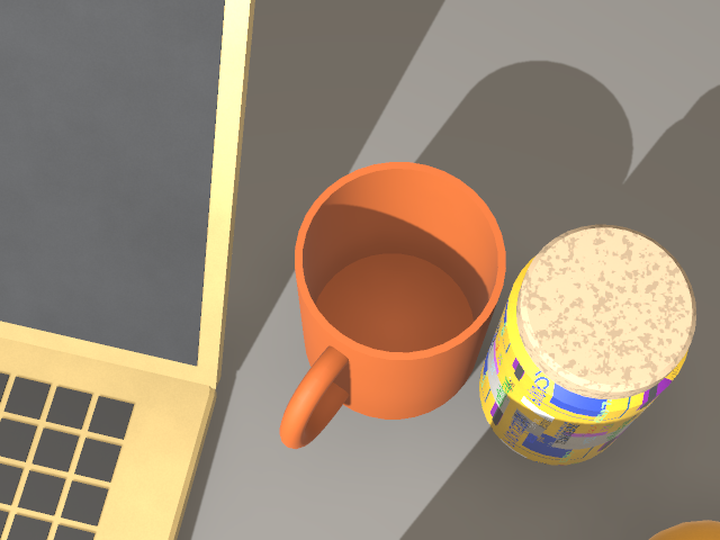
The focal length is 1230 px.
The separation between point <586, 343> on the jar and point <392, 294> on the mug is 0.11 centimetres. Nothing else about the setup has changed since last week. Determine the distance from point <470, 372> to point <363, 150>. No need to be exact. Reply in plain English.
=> Close to 12 centimetres.
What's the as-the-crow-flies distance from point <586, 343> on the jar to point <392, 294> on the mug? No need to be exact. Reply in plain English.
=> That 0.11 centimetres doesn't fit this picture. I'd estimate 15 centimetres.
